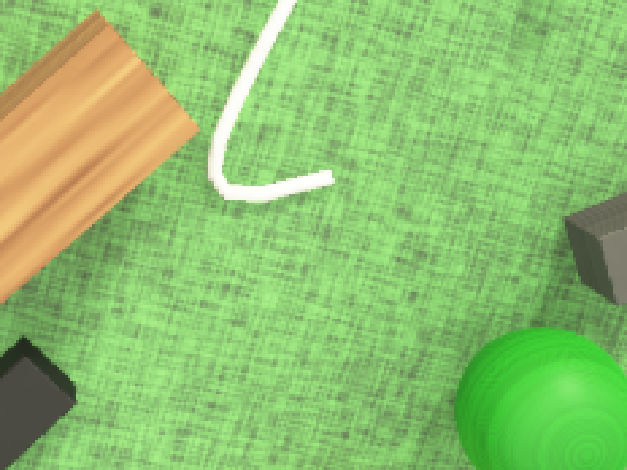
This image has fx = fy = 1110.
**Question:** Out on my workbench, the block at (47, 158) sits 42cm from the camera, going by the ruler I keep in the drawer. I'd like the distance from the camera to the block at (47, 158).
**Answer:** 42cm

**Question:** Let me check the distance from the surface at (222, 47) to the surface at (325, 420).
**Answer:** About 19.6cm

